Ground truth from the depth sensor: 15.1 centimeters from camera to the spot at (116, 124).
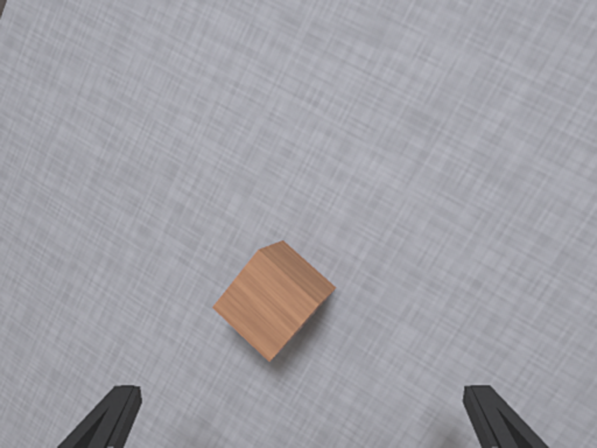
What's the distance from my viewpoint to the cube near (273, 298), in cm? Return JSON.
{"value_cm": 12.2}
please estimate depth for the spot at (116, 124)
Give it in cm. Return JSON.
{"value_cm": 15.1}
